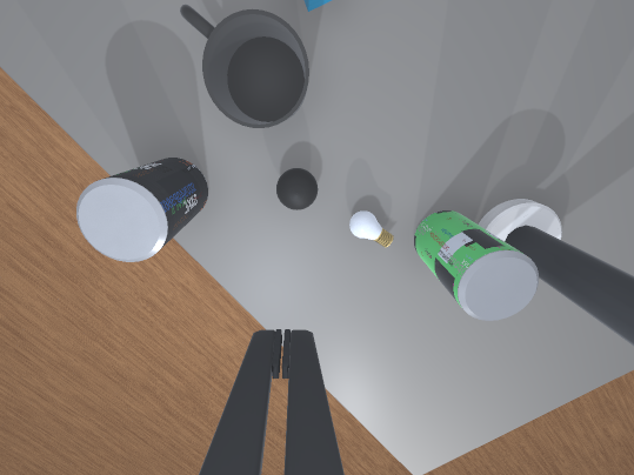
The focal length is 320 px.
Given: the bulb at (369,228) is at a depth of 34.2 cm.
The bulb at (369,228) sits 34.2 cm from the camera.
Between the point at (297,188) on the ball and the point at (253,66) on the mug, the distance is 12.2 cm.
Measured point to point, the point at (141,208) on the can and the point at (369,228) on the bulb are 21.4 cm apart.
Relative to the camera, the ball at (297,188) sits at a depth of 31 cm.
